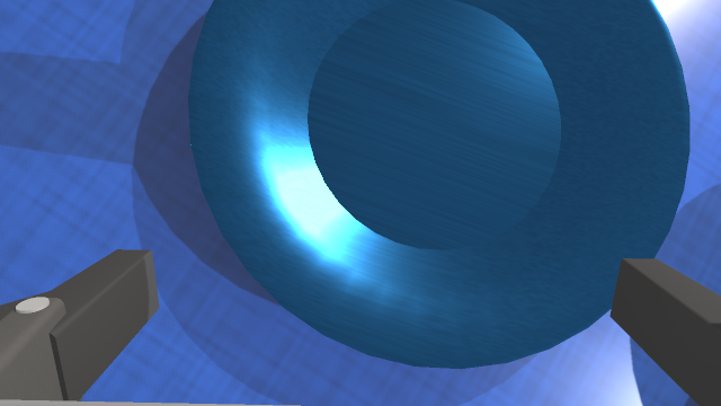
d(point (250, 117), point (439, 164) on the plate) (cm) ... 7.1
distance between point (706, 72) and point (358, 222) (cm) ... 16.1
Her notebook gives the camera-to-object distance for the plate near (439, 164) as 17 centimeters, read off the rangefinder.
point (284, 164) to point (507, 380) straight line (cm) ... 11.5
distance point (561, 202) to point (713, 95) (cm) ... 8.7
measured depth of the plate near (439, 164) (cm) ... 17
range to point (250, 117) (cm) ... 15.6
